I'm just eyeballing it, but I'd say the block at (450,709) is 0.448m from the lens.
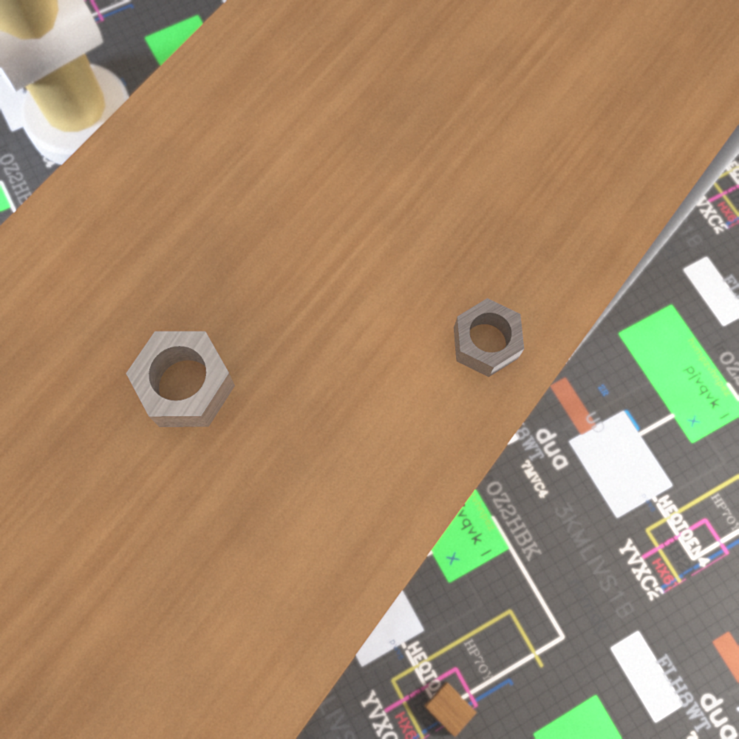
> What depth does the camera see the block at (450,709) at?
Maybe 0.794m.
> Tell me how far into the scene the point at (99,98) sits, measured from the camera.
Approximately 0.942m.
